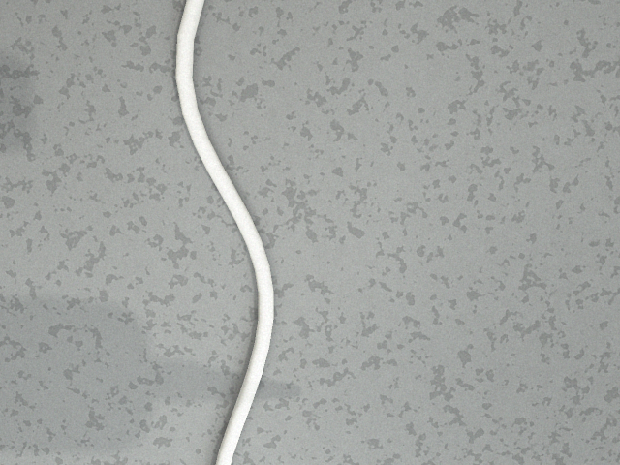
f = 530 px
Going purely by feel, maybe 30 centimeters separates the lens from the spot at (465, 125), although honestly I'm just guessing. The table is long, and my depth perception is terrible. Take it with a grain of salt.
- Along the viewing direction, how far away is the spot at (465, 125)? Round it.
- 21 centimeters
